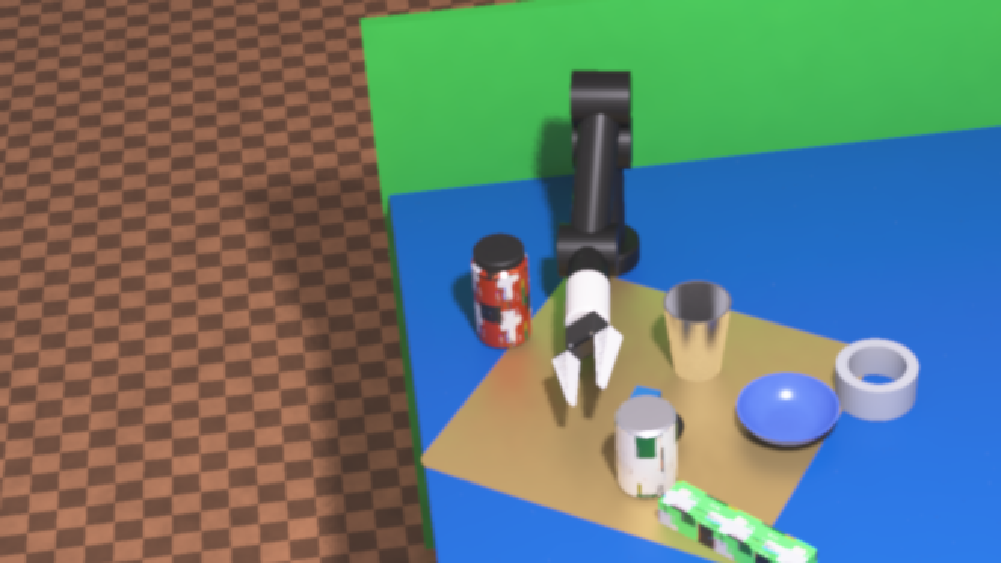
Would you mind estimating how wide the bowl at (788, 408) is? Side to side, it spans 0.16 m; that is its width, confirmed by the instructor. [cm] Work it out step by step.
Physical size ≈ 16.0 cm (as stated)
Answer: 16.0 cm
